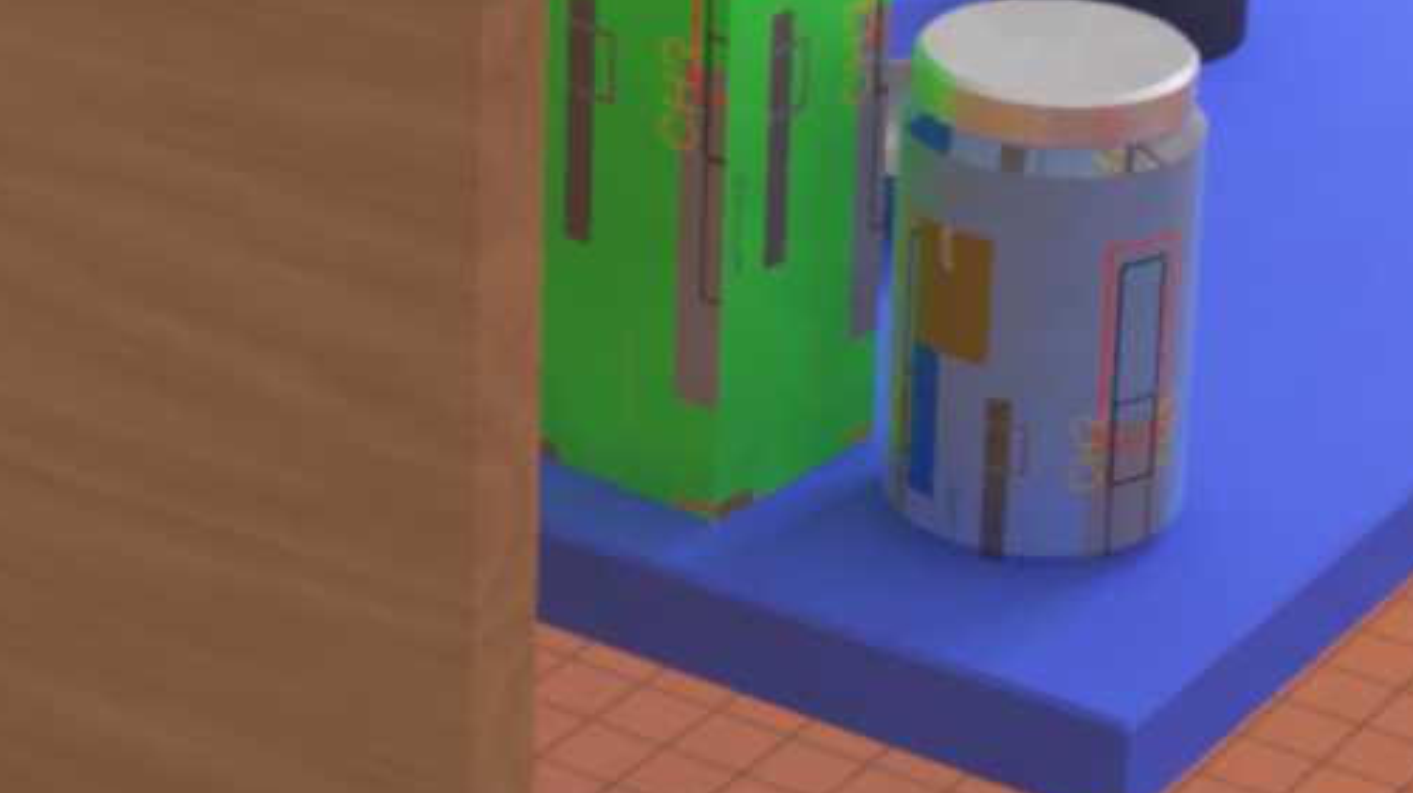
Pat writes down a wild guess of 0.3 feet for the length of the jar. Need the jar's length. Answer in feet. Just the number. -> 0.5
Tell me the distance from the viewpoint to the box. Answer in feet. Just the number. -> 4
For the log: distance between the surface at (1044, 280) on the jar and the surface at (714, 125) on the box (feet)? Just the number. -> 0.3
